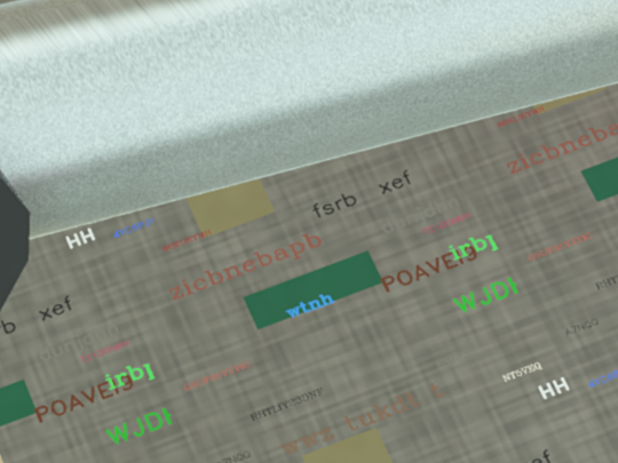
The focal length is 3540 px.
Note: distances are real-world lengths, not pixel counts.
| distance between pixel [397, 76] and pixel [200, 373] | 1.29 m |
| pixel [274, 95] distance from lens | 0.63 m |
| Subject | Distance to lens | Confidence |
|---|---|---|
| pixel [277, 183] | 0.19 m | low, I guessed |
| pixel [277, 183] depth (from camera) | 2 m |
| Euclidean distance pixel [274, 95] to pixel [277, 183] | 1.36 m |
